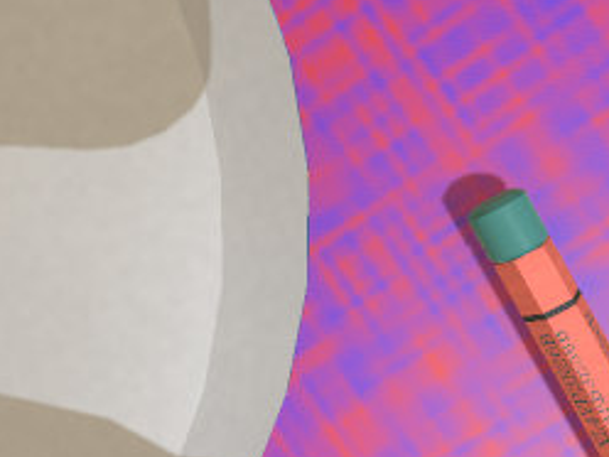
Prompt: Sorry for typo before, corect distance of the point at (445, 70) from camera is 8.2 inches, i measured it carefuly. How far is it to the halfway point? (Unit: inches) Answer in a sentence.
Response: That comes to 4.1 inches.

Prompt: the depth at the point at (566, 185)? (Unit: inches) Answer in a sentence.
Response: Seen from the camera, the point at (566, 185) lies at a depth of 8.3 inches.

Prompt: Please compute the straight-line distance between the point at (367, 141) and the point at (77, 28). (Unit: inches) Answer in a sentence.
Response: The vector from the point at (367, 141) to the point at (77, 28) has a length of 6.4 inches.

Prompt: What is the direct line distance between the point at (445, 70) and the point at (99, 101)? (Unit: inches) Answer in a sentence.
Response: The segment joining the point at (445, 70) and the point at (99, 101) has a length of 6.5 inches.

